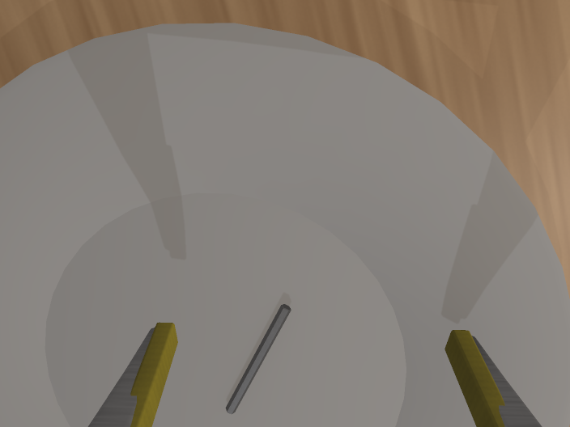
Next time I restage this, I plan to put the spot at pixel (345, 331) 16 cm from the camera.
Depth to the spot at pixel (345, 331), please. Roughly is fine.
15 cm
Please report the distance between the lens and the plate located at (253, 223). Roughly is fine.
14 cm
